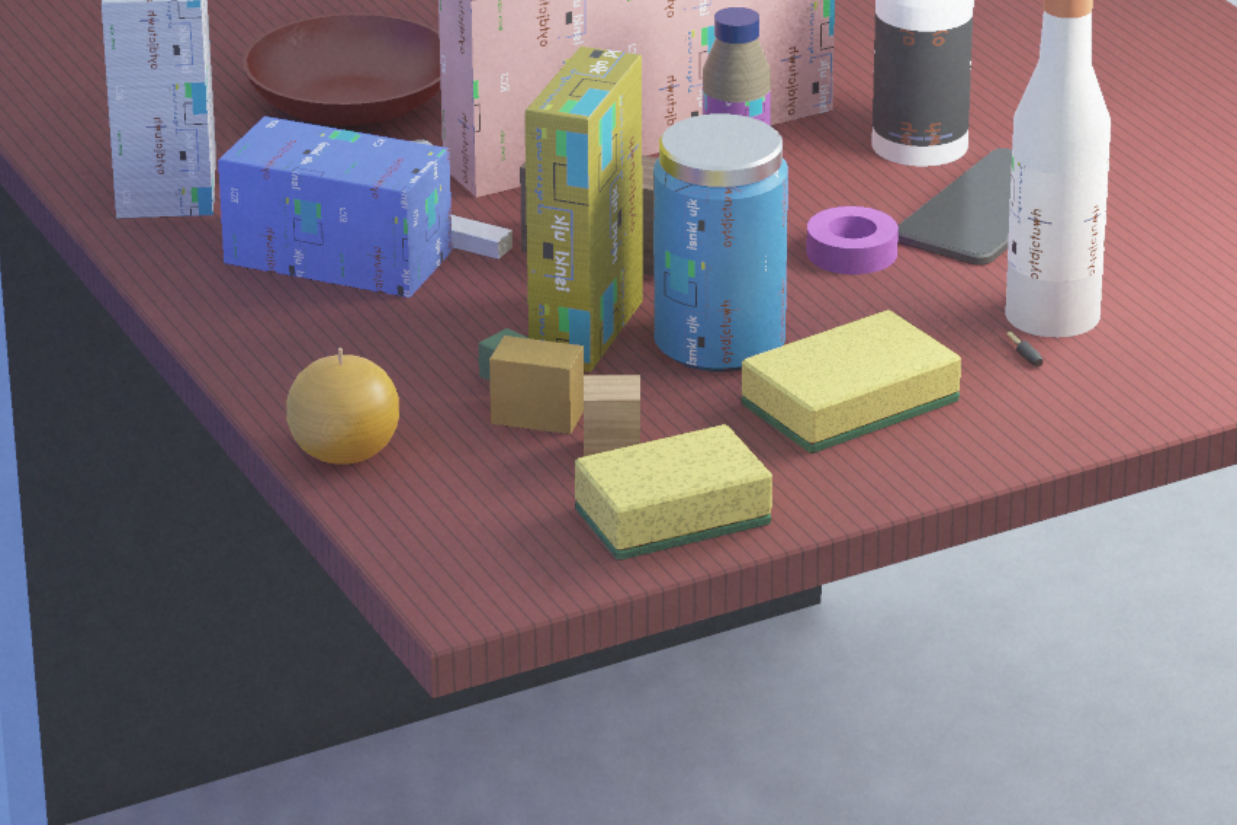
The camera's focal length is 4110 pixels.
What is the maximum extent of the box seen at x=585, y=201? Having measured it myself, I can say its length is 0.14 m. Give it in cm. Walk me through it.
Real span = 14.0 cm (your figure)
So the length is 14.0 cm.
